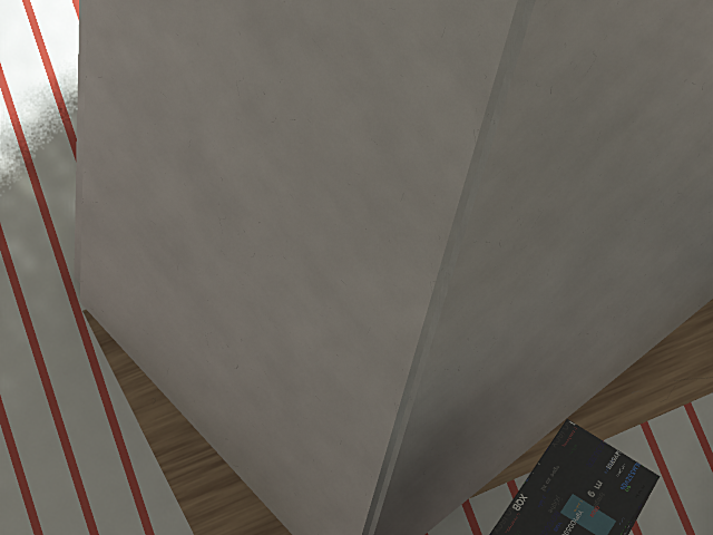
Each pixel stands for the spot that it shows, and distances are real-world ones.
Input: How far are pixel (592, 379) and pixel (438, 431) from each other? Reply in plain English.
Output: The 3D distance between pixel (592, 379) and pixel (438, 431) comes to 0.21 m.
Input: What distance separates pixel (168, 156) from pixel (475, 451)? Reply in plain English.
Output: Taking depth into account, pixel (168, 156) and pixel (475, 451) are 0.27 m apart.
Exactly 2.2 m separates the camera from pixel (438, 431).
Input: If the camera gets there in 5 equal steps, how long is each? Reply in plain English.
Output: It works out to 0.44 m.
